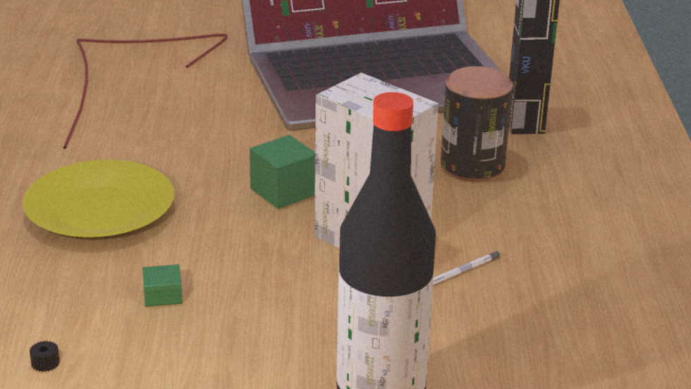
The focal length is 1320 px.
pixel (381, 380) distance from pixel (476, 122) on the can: 44.7 centimetres
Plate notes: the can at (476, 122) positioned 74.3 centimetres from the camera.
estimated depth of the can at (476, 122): 74.3 centimetres
